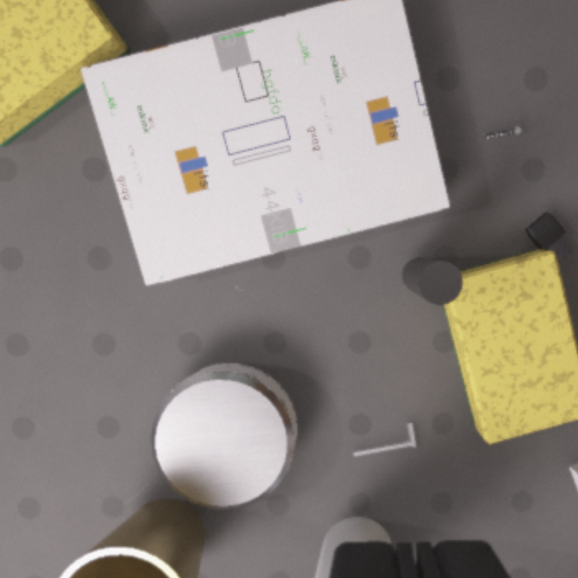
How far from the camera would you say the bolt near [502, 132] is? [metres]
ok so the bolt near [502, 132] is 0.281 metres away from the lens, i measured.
0.281 metres
